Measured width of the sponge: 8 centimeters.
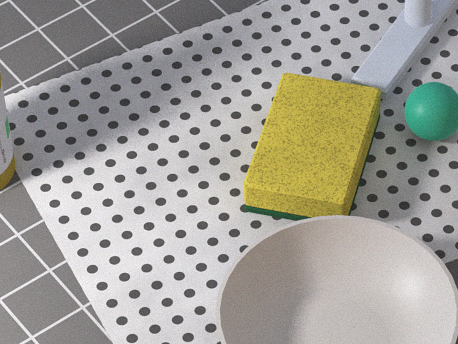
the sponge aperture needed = 8 centimeters.
